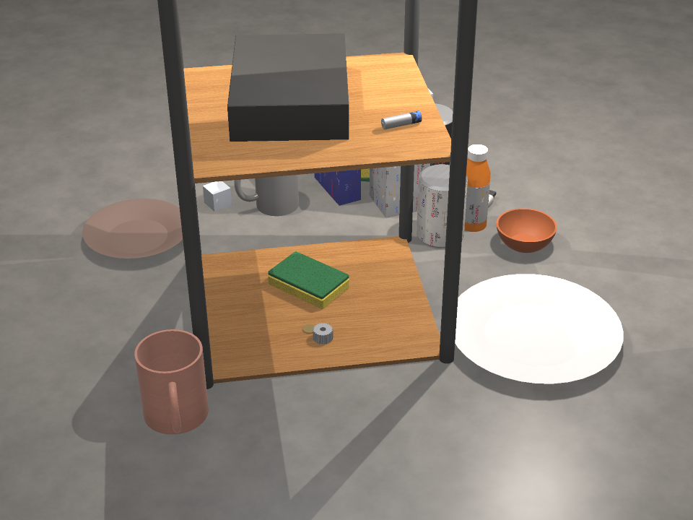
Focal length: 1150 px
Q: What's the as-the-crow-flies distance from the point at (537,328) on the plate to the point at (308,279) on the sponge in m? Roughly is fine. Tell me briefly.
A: Around 0.3 m, point to point.
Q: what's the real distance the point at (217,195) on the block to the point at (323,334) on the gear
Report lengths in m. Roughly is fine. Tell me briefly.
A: My estimate is 0.4 m.
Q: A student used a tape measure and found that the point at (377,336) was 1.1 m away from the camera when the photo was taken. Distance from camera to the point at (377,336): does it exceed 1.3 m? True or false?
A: false
